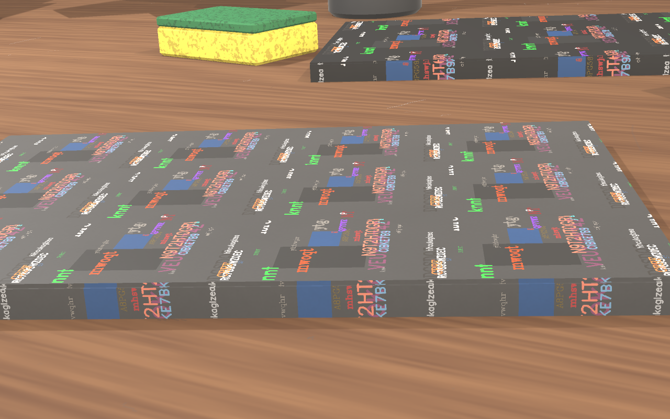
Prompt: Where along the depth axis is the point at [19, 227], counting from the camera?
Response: About 298 mm

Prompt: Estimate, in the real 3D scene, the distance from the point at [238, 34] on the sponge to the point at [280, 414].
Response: About 425 mm

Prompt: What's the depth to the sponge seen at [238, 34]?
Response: About 600 mm

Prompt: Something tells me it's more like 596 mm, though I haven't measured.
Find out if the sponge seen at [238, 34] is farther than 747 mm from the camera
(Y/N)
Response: N

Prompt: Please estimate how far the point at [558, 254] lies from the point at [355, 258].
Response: About 53 mm

